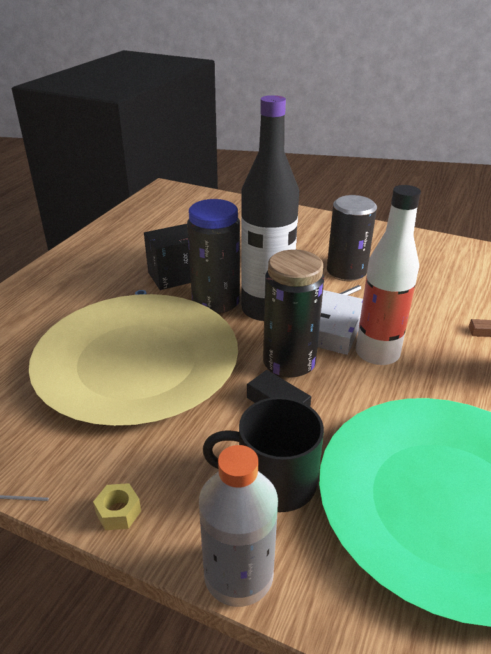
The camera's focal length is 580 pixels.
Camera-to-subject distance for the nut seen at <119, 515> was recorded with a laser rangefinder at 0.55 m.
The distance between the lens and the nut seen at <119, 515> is 0.55 m.
